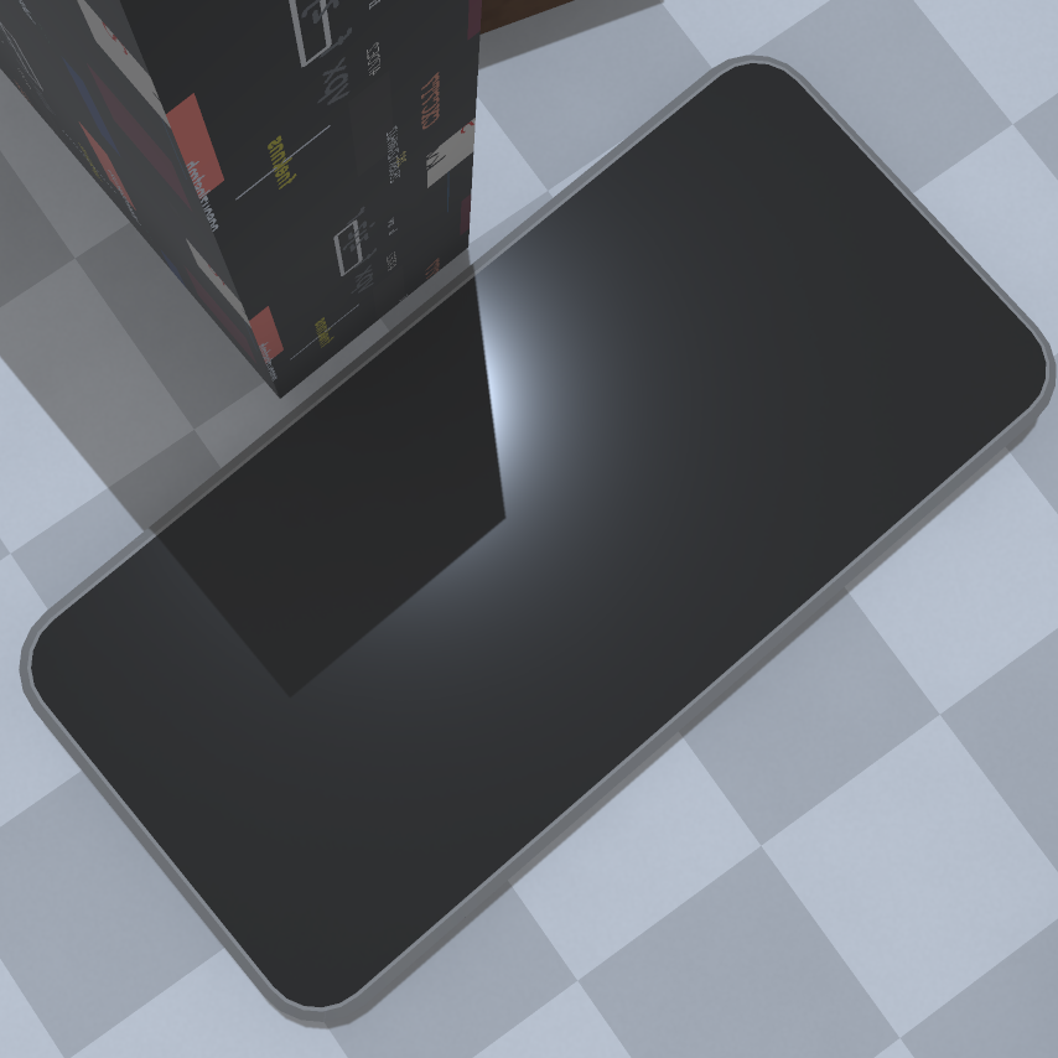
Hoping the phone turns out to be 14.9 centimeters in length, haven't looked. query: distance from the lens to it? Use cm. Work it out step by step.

Real size ≈ 14.0 cm
Opposite edges: (150, 855), (913, 194)
Size in the image = sqrt((913 - 150)^2 + (855 - 194)^2) = 1009 px
Focal length ≈ 1620 px
Depth = focal length * real size / size in the image = 1620 * 14.0 / 1009 = 22.5 cm
